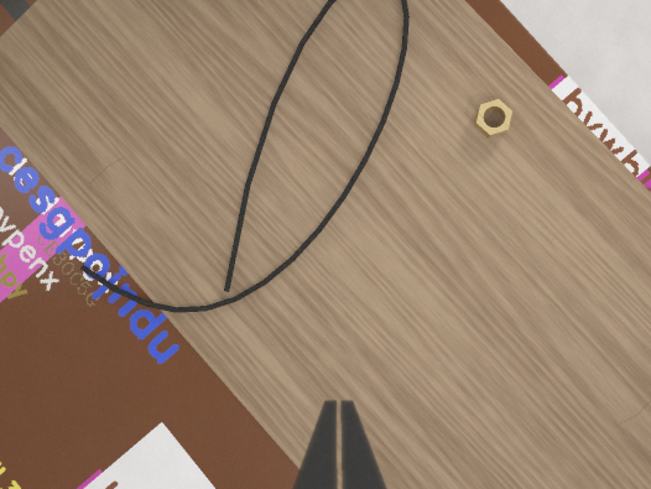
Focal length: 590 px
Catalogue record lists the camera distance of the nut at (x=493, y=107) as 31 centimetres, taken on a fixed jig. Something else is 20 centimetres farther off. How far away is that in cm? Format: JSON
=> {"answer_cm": 51}
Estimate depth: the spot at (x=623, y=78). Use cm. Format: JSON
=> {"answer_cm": 91.7}
